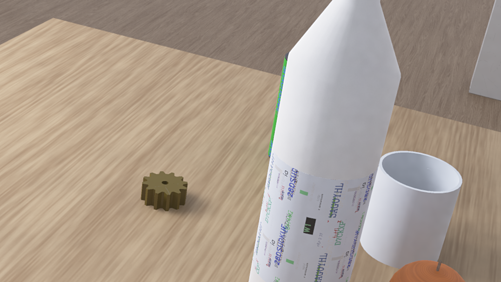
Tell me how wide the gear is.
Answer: Around 1.8 inches
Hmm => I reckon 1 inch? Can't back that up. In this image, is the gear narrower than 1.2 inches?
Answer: No
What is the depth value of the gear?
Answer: Around 32.6 inches
